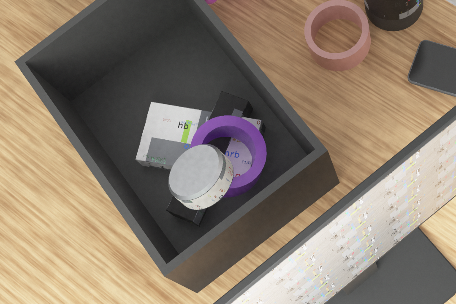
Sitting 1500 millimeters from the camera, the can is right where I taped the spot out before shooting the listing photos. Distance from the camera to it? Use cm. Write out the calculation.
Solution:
Depth ≈ 150.0 cm, as given
There's nothing to calculate: the depth is 150.0 cm.
